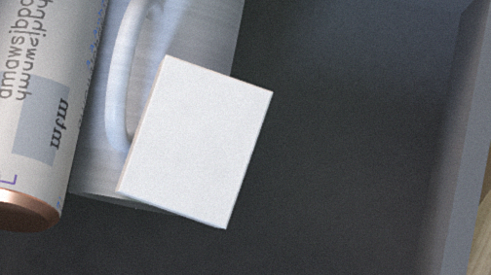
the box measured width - 51 mm
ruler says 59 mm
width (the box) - 59 mm
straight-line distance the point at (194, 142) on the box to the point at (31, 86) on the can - 107 mm
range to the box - 1084 mm
